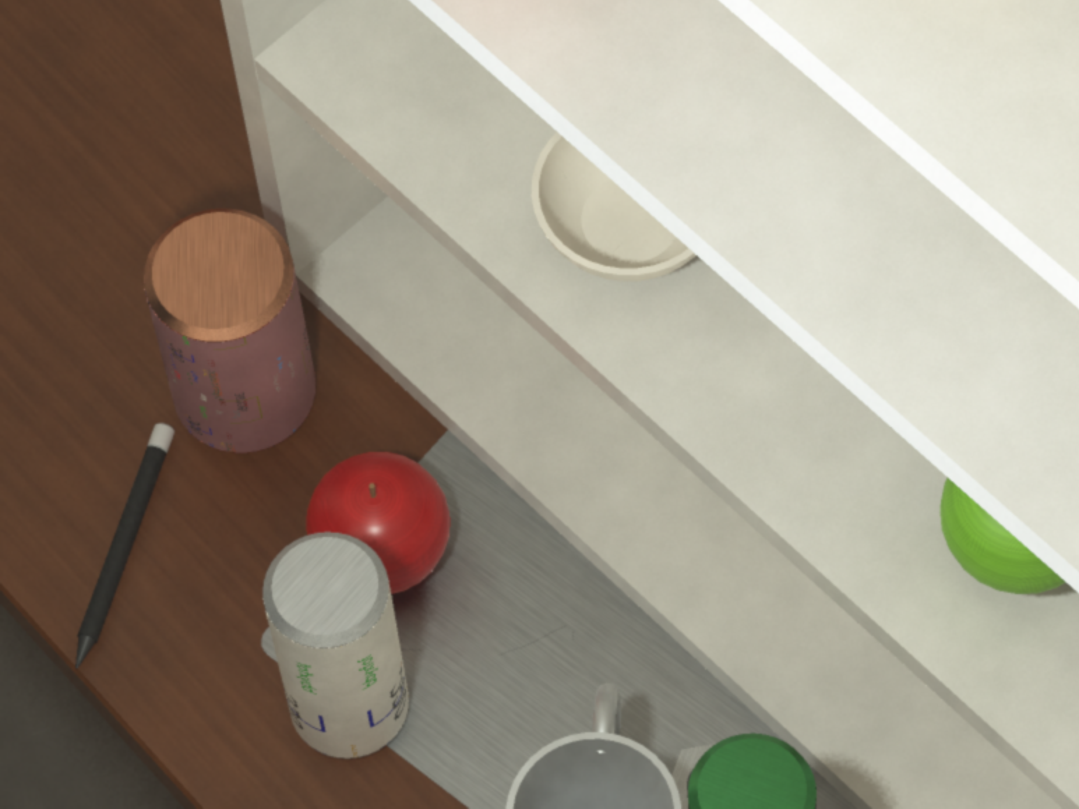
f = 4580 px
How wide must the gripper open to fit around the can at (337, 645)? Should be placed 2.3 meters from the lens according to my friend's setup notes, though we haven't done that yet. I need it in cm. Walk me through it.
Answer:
Distance from the camera: about 194.6 cm
Edges: (276, 656), (397, 634)
Size in pixels = sqrt((397 - 276)^2 + (656 - 634)^2) = 123 px
Actual size = distance from the camera * size in pixels / focal length = 194.6 * 123 / 4580 = 5.2 cm
